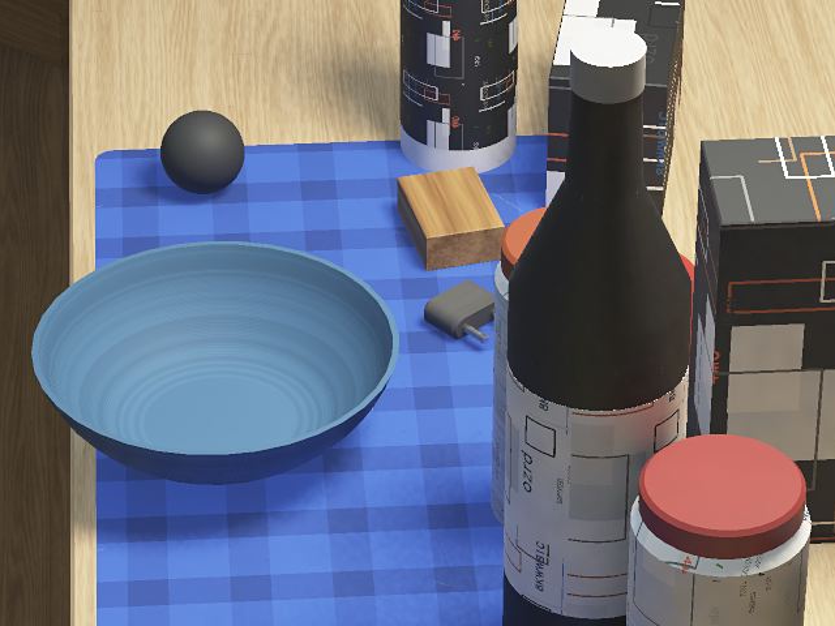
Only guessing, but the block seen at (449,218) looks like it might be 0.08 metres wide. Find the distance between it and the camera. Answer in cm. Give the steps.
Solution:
Real size ≈ 4.7 cm
Edges: (404, 225), (496, 211)
Size in the image = √((496 - 404)² + (225 - 211)²) = 93 px
Focal length ≈ 3940 px
Distance from the camera = focal length · real size / size in the image = 3940 · 4.7 / 93 = 199.1 cm
